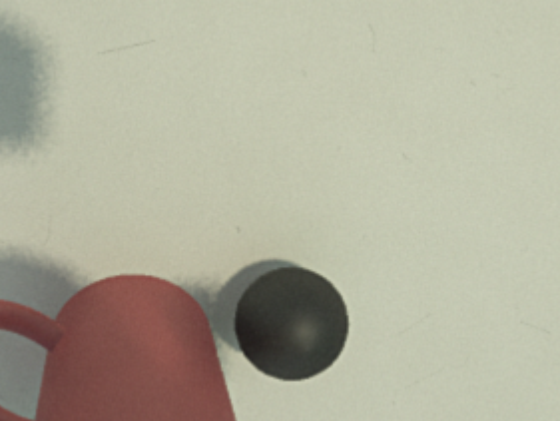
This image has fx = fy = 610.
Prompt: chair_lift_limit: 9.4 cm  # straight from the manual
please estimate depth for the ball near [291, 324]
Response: approx. 20.7 cm

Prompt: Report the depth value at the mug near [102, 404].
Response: approx. 15.4 cm

